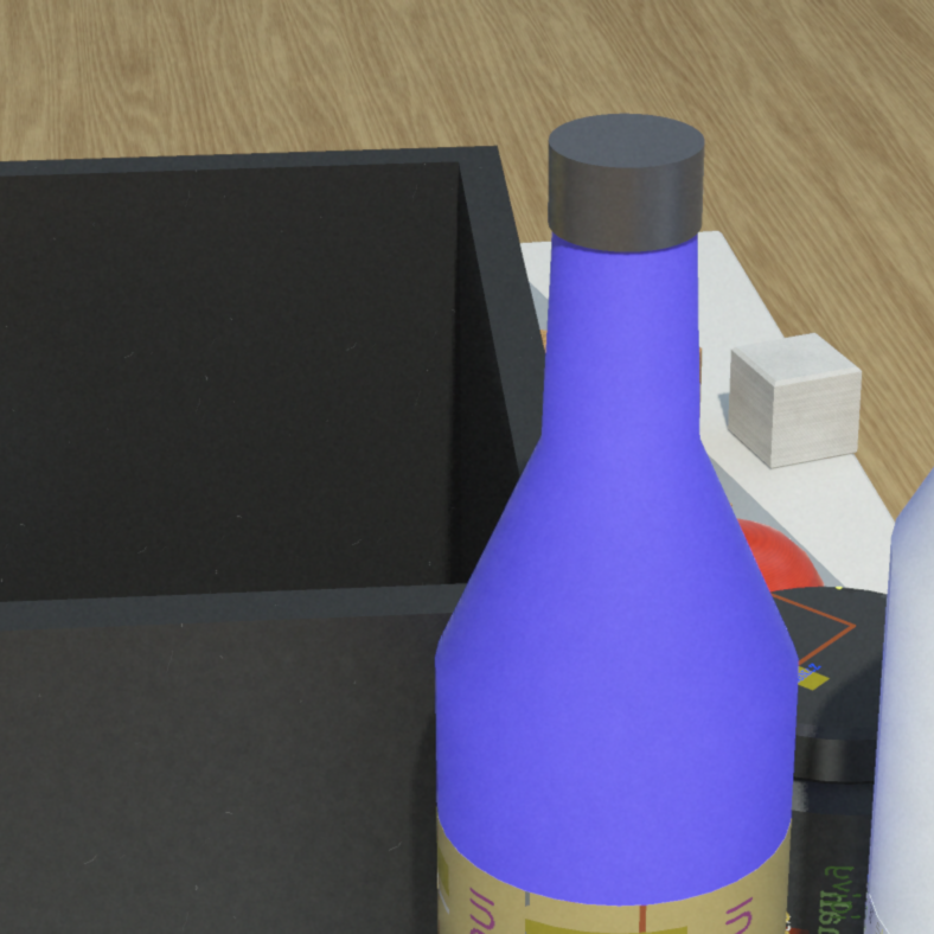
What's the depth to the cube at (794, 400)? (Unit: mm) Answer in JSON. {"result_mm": 1092}
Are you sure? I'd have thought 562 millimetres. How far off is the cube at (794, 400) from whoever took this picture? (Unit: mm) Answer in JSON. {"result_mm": 1092}
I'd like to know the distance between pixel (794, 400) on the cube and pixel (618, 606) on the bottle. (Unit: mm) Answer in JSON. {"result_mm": 527}
